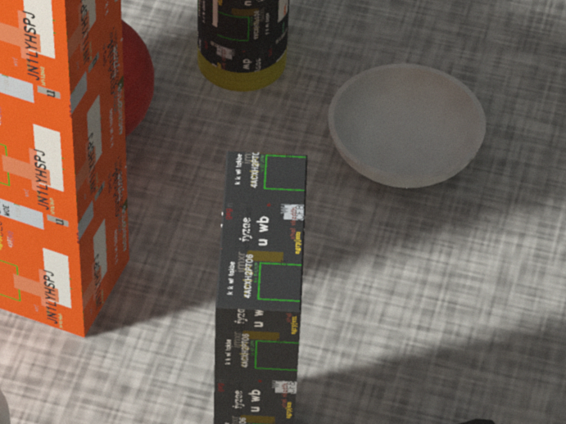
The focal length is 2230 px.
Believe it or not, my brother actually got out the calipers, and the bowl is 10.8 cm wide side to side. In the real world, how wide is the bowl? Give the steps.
Actual size = 10.8 cm (your figure)
No estimate is needed, so the answer is 10.8 cm.
